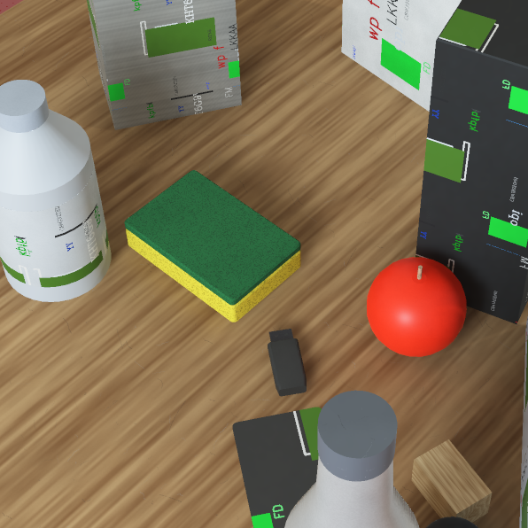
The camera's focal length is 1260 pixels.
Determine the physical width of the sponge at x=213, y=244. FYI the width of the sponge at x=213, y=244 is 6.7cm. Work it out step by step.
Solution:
Actual size = 6.7 cm, as given
So the width is 6.7 cm.
